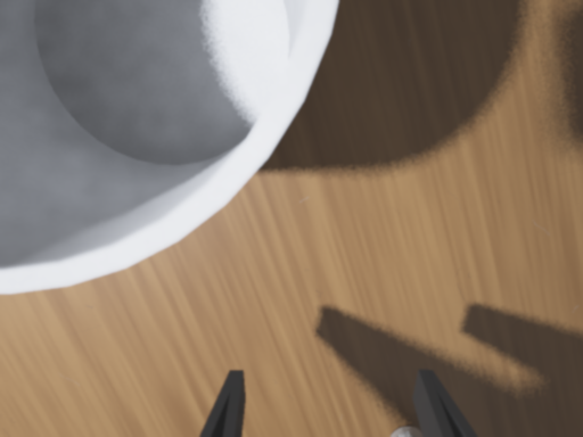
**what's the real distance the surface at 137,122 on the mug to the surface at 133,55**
About 2 cm.

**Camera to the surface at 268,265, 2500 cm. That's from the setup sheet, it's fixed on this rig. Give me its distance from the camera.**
It looks closer to 14.9 cm, so I'd double-check that 2500 cm.

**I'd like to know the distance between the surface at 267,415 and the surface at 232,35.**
About 14.1 cm.

